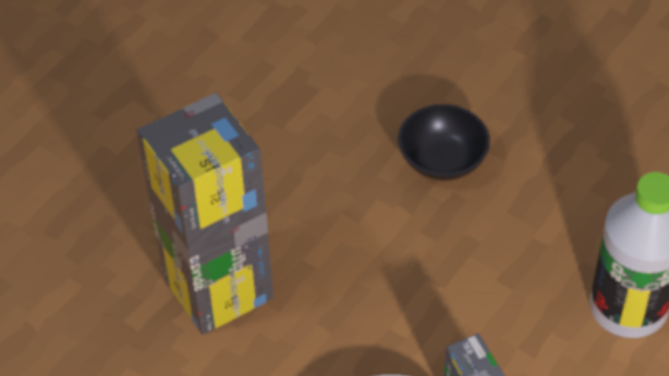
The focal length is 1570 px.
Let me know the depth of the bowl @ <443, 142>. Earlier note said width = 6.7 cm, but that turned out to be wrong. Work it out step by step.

True span ≈ 7.5 cm
Opposite edges: (414, 111), (474, 171)
Span in pixels = √((474 − 414)² + (171 − 111)²) = 85 px
Depth = focal length × true span ÷ span in pixels = 1570 × 7.5 ÷ 85 = 138.5 cm
